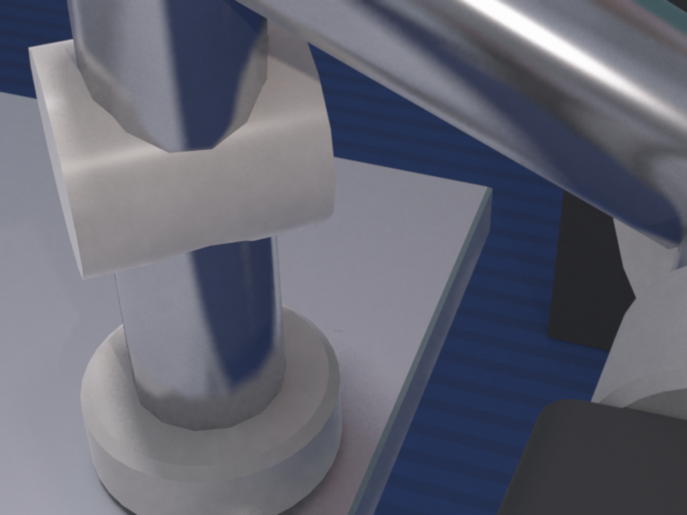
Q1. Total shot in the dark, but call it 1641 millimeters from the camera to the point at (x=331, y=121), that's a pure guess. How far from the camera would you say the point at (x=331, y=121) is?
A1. 1912 millimeters

